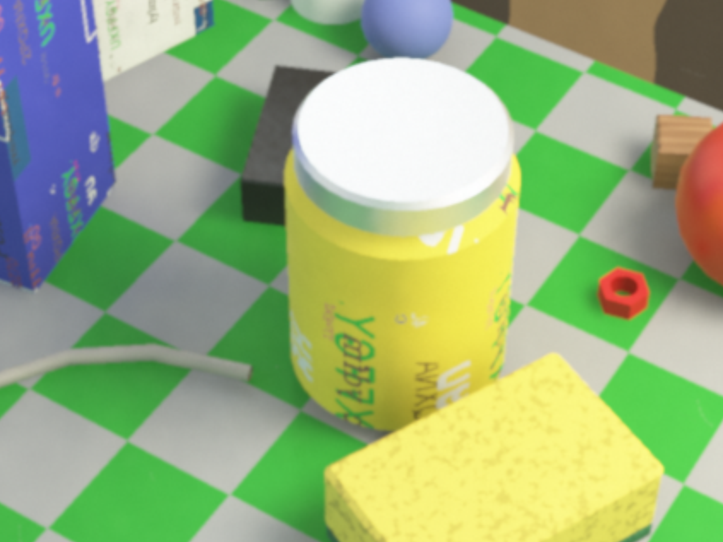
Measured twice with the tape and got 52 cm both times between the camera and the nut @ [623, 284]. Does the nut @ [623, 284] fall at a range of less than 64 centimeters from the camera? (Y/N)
Y

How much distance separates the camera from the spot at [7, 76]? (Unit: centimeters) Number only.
46.9

